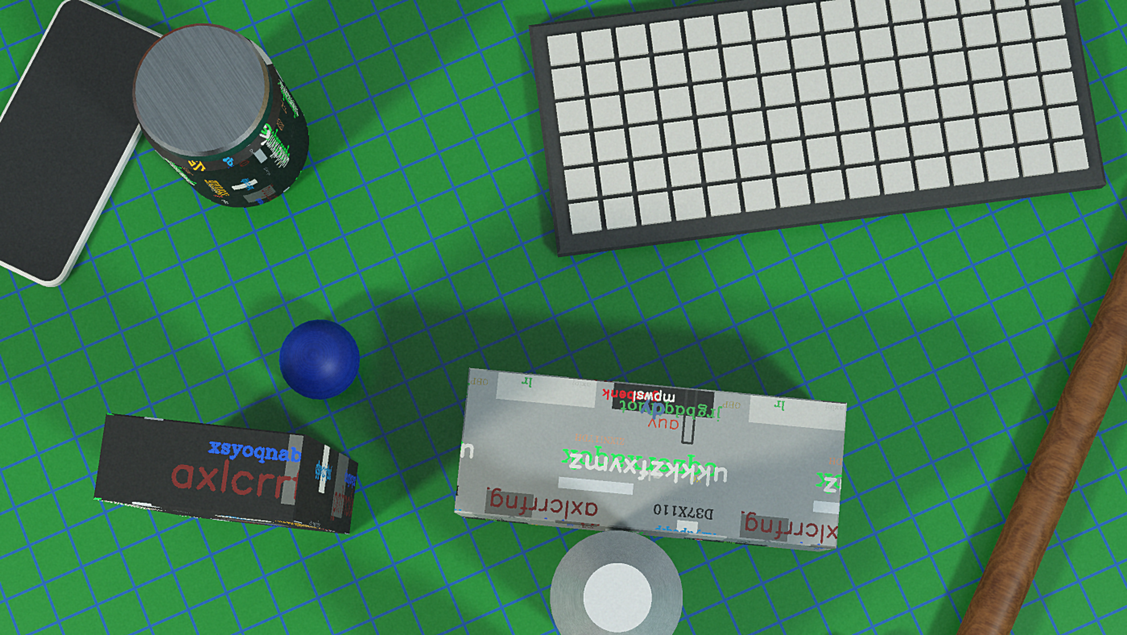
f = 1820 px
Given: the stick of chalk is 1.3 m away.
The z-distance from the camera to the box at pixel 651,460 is 0.908 m.
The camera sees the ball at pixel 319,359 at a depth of 0.951 m.
